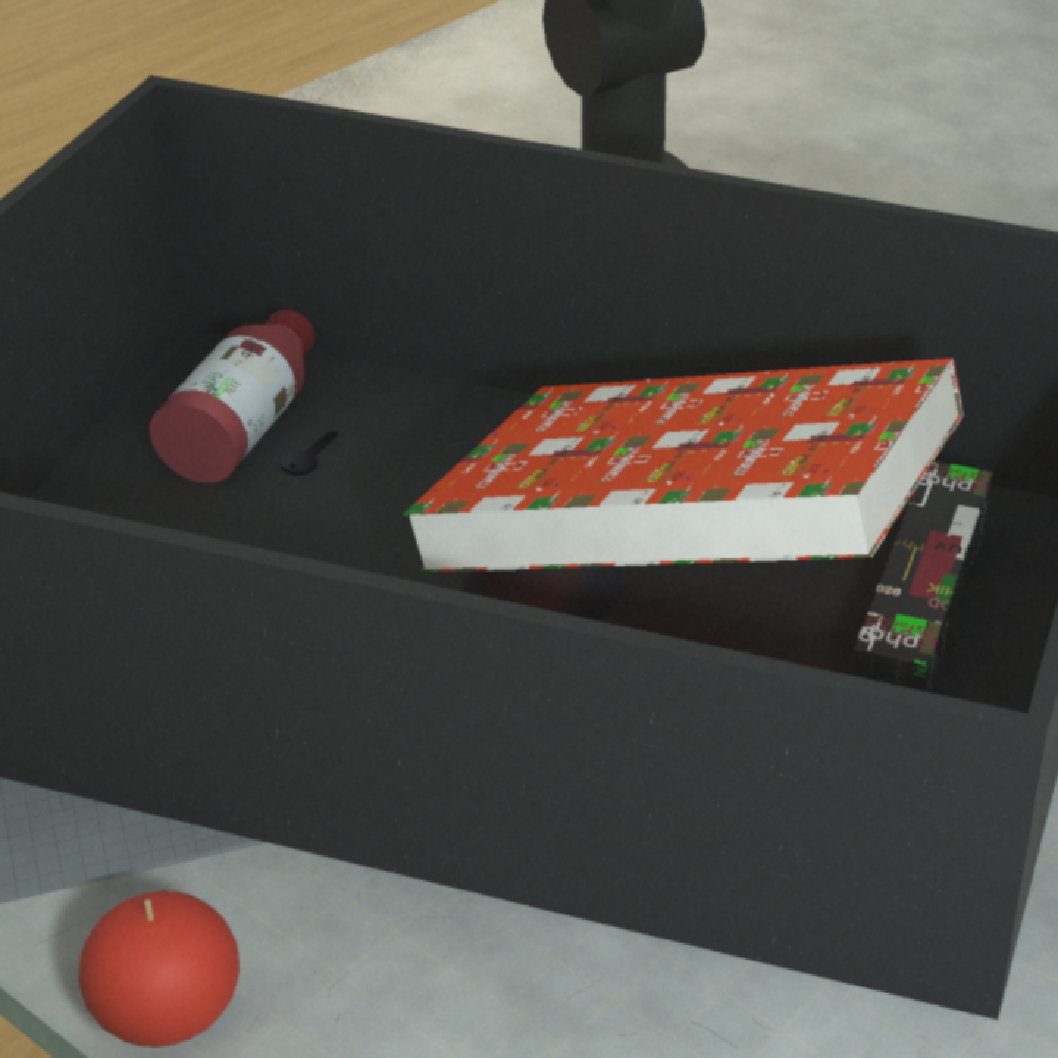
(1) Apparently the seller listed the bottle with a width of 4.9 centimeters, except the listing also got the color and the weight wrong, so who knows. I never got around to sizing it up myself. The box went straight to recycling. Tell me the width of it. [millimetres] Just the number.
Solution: 51
